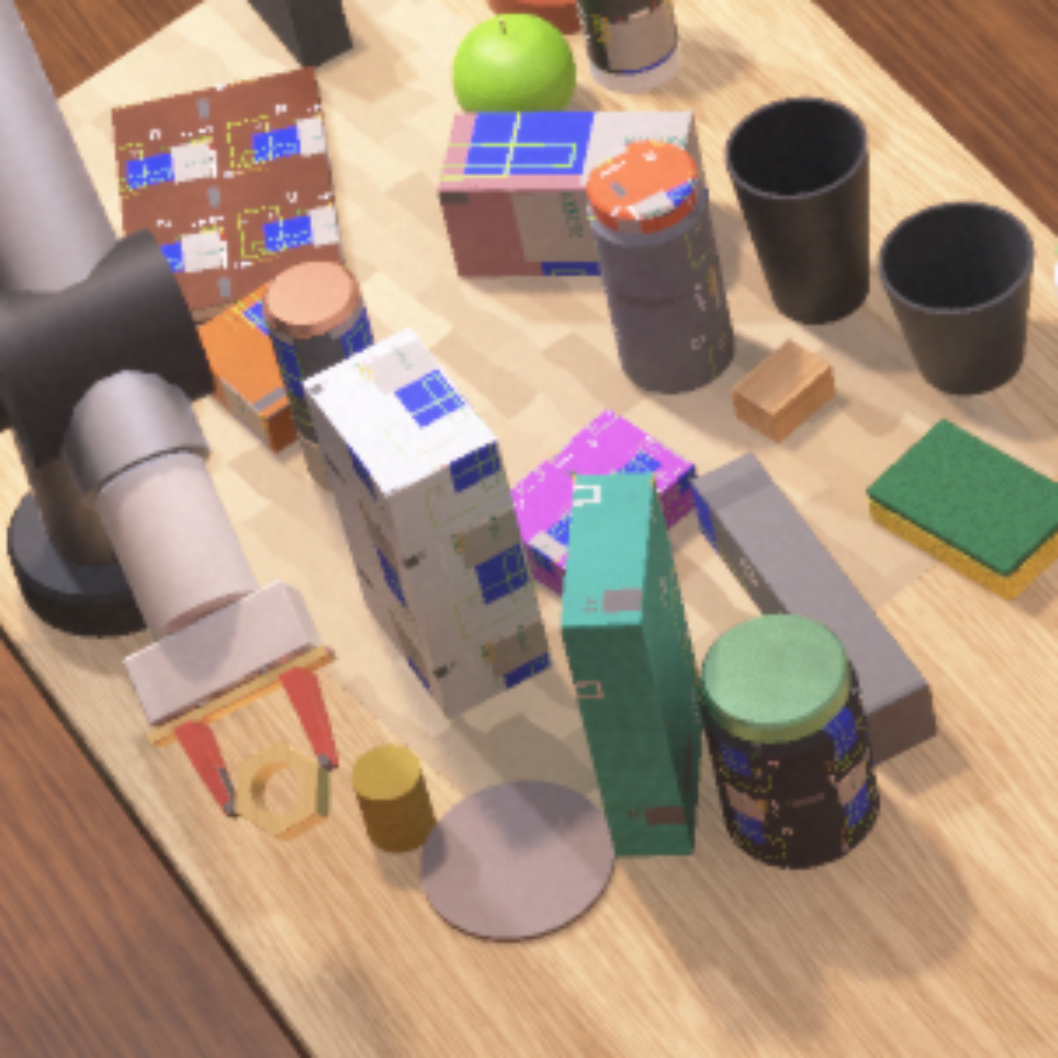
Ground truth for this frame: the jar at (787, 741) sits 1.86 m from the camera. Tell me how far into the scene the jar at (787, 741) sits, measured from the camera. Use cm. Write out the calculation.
Distance = 186.0 cm (from the question)
No estimate is needed, so the answer is 186.0 cm.
